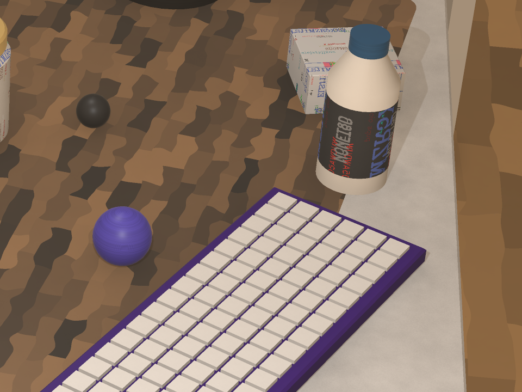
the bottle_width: 5 centimetres.
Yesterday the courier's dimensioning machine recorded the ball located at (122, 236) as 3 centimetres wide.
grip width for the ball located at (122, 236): 3 centimetres.
